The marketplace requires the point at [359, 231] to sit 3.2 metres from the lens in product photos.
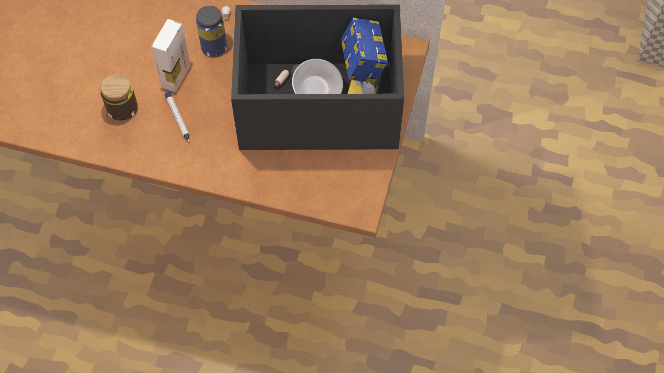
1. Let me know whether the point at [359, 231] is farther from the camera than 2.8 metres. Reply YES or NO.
NO
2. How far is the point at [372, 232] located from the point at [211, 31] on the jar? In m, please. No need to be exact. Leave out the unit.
0.6
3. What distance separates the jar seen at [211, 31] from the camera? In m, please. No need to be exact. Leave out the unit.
2.5
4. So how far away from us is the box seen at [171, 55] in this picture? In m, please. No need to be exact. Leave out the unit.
2.4
